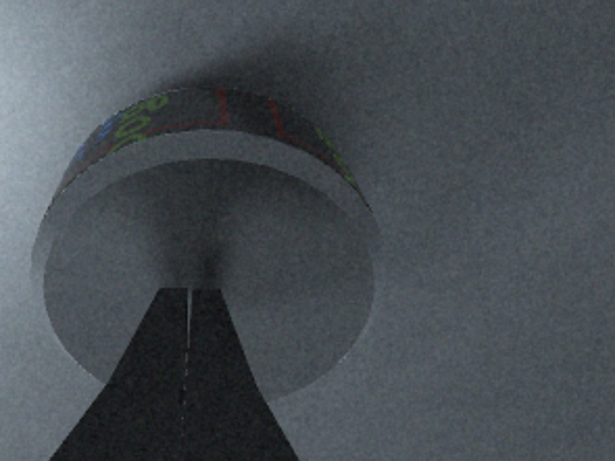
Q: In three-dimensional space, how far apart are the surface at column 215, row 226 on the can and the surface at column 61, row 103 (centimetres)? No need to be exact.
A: around 5 cm
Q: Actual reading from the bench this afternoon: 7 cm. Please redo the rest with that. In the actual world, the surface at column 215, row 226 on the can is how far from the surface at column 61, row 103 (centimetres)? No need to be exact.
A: 7 cm
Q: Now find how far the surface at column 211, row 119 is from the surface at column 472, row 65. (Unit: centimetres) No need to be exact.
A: around 9 cm
